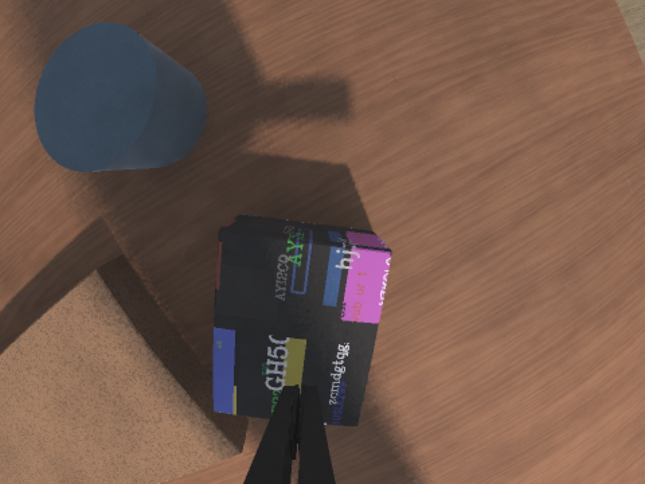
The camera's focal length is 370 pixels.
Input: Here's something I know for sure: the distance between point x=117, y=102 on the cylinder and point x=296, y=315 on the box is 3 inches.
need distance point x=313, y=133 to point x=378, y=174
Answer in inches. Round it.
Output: 1 inch
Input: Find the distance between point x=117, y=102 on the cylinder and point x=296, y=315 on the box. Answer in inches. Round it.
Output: 3 inches
